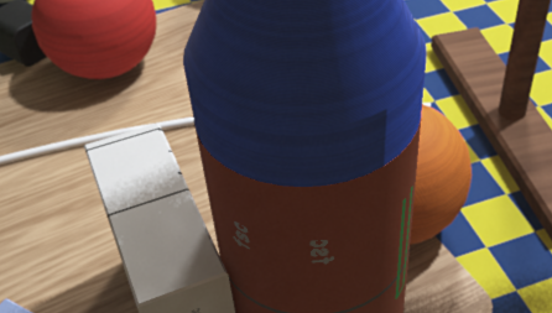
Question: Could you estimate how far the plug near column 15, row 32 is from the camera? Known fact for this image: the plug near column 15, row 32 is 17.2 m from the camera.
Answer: That 17.2 m doesn't fit this picture. I'd estimate 17.2 inches.

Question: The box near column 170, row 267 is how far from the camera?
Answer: Looks like 9.6 inches.

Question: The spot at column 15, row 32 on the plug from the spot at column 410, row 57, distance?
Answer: Around 12.2 inches.

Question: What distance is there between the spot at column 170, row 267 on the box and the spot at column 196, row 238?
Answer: Straight line: 0.6 inches.

